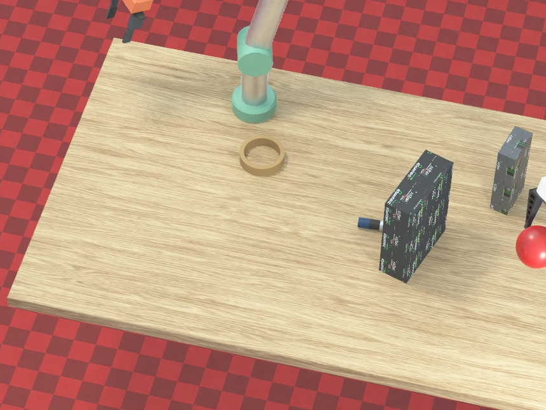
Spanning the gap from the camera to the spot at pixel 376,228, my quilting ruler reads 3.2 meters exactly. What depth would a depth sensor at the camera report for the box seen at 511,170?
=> approx. 3.15 meters
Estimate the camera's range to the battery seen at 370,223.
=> approx. 3.2 meters
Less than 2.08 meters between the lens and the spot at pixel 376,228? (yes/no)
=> no
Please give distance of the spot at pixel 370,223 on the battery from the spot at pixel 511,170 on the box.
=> approx. 0.23 meters
